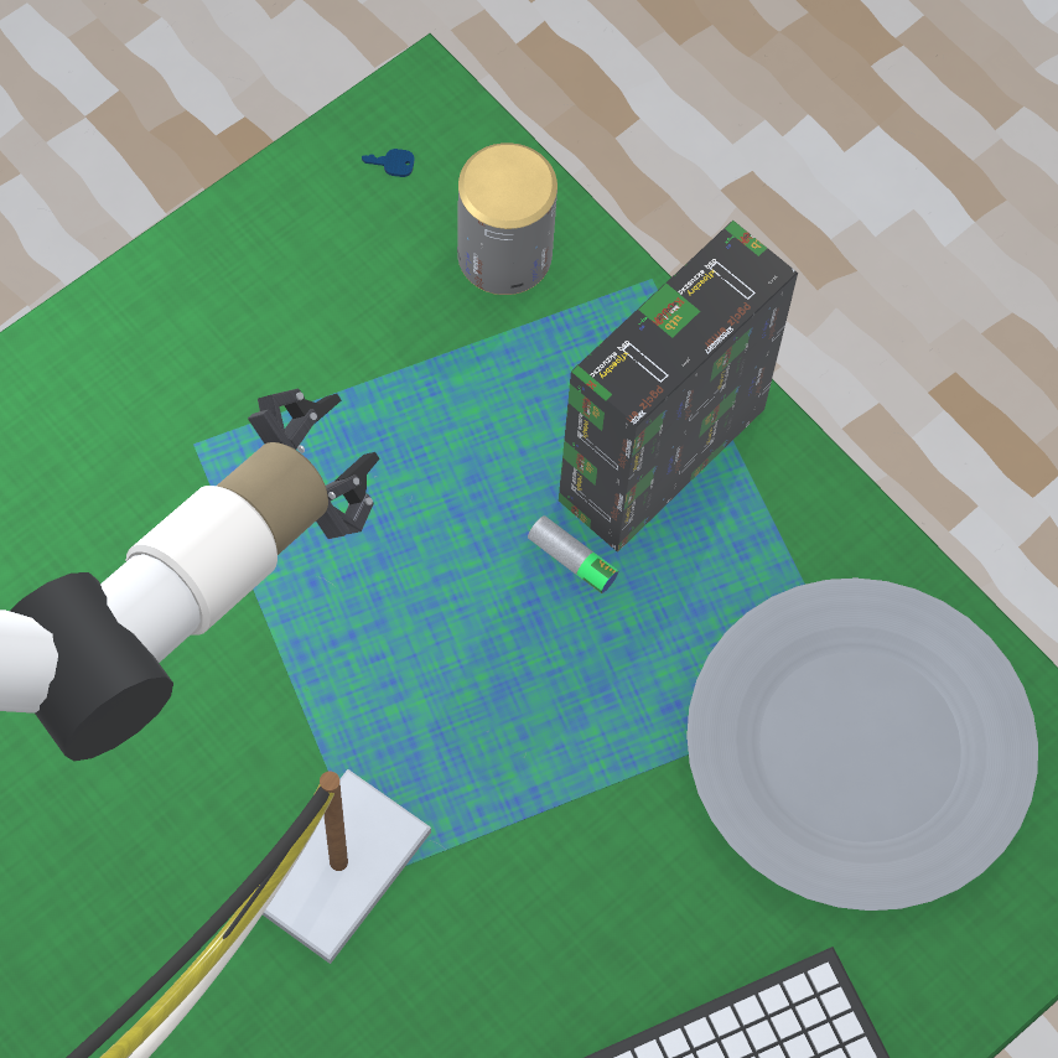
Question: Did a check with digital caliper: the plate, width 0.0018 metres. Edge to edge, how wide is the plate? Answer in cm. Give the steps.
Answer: 0.0018 metres can't be right, so I'll go by the picture.
Distance ~ 195.1 cm
Opposite edges: (738, 620), (986, 868)
Span in the image = sqrt((986 - 738)**2 + (868 - 620)**2) = 351 px
Focal length ~ 2720 px
Actual span = distance * span in the image / focal length = 195.1 * 351 / 2720 = 25.2 cm
